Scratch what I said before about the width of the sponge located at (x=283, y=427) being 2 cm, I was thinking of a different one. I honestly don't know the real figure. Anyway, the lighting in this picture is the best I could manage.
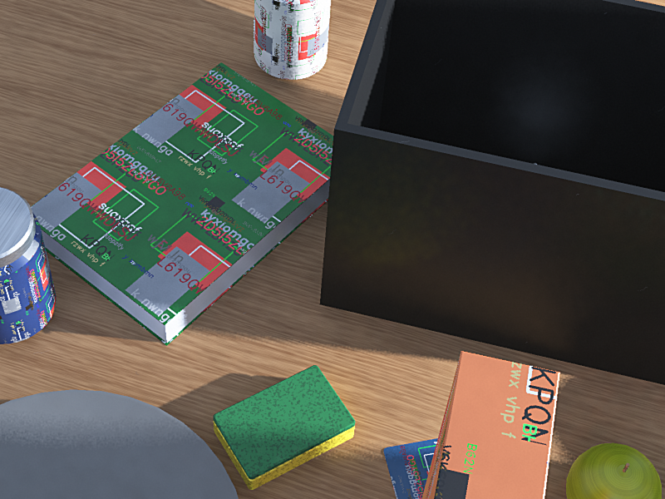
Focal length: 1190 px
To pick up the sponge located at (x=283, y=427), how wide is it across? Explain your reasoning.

Distance from the camera ≈ 92.1 cm
Opposite edges: (265, 389), (303, 463)
Span in the image = sqrt((303 - 265)^2 + (463 - 389)^2) = 83 px
Actual span = distance from the camera * span in the image / focal length = 92.1 * 83 / 1190 = 6.4 cm
